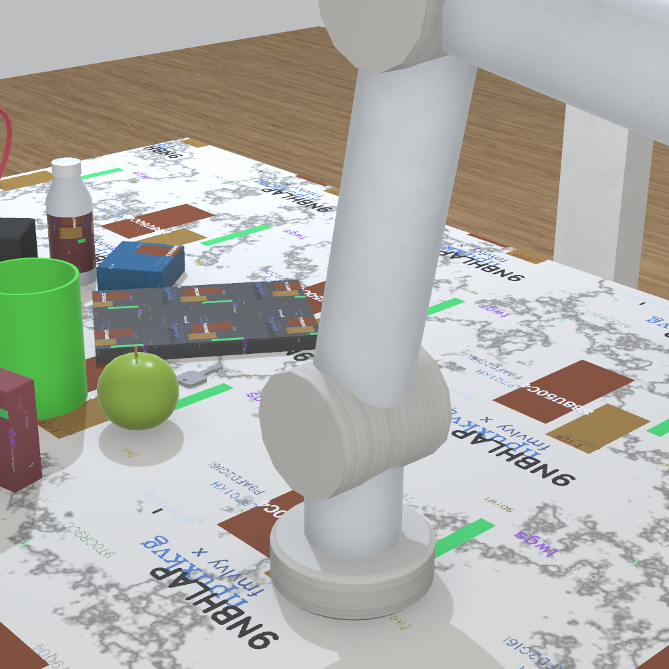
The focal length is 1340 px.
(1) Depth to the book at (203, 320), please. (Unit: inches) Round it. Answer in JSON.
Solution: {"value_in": 51}
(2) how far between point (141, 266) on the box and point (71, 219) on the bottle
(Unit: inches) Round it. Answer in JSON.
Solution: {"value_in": 3}
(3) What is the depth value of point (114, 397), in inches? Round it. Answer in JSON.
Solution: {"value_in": 43}
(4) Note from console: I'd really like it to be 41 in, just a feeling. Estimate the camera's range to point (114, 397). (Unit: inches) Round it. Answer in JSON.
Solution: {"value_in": 43}
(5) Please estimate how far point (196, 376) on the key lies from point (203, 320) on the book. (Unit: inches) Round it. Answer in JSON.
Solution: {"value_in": 4}
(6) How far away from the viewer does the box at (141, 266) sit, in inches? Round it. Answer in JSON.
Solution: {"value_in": 55}
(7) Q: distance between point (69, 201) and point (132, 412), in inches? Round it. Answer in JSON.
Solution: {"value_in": 14}
